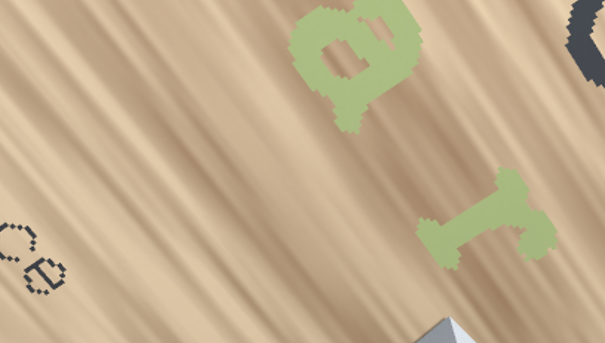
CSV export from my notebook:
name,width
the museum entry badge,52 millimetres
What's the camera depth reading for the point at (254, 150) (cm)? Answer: 11.3
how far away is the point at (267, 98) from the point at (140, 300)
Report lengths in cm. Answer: 3.2
